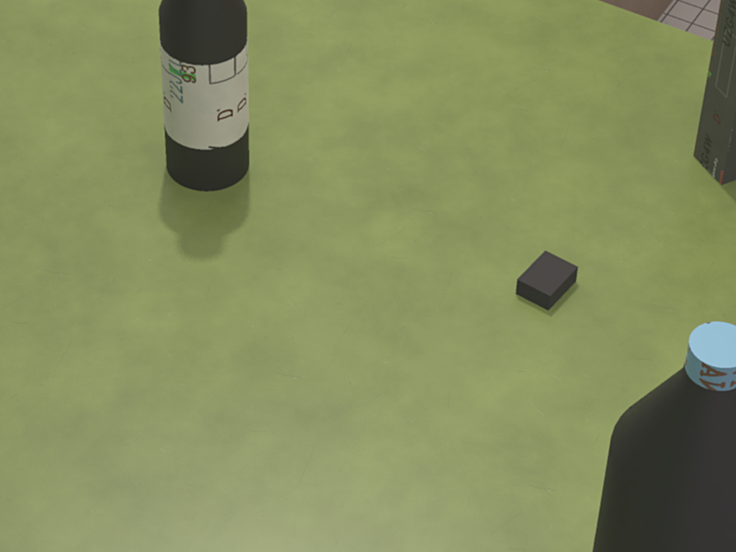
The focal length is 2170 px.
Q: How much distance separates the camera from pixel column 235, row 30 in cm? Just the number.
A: 145.6
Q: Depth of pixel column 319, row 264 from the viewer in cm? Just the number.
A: 149.5
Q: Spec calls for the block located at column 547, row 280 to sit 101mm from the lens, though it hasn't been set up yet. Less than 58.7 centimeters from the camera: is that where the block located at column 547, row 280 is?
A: Nope.
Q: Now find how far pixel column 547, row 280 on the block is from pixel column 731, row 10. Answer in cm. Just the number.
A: 22.3
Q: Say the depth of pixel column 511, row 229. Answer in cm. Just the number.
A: 152.5
